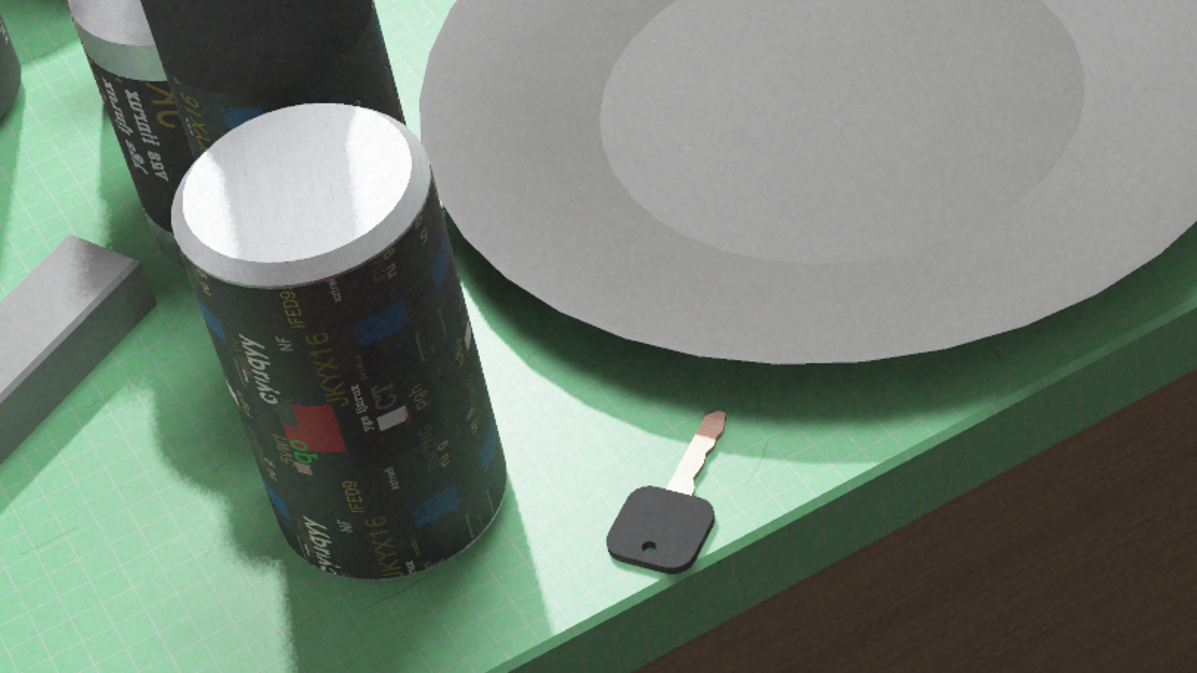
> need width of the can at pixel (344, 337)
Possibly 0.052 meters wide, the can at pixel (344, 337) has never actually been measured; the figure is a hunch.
0.064 meters.
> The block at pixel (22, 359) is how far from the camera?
0.741 meters.
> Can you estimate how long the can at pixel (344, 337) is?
0.132 meters.
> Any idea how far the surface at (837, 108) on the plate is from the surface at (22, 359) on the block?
0.262 meters.
